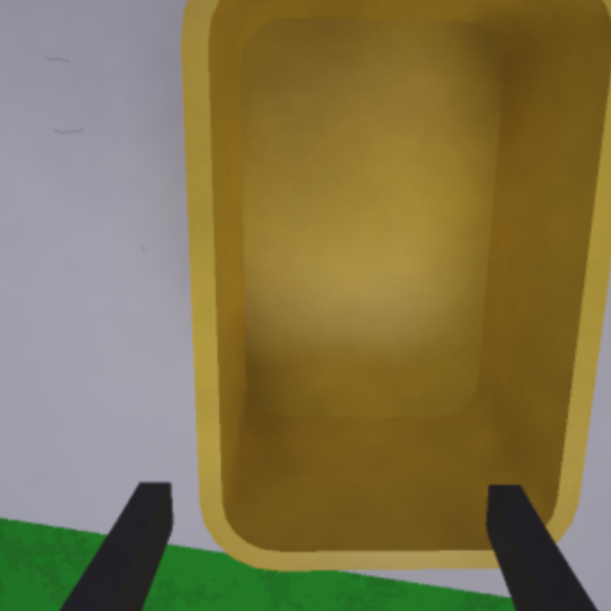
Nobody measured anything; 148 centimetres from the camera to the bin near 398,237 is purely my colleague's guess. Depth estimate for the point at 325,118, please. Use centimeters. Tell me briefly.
The depth is 23.7 cm.
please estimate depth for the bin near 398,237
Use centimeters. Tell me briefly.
The bin near 398,237 sits about 25 cm away.
